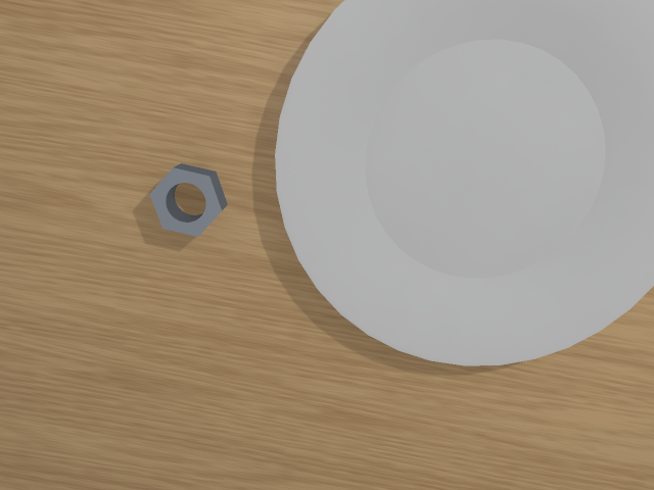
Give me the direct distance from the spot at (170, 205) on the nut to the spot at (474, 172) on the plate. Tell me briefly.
Straight line: 7.5in.
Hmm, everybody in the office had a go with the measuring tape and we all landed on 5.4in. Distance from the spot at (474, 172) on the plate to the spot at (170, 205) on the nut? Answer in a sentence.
I get 5.4in.
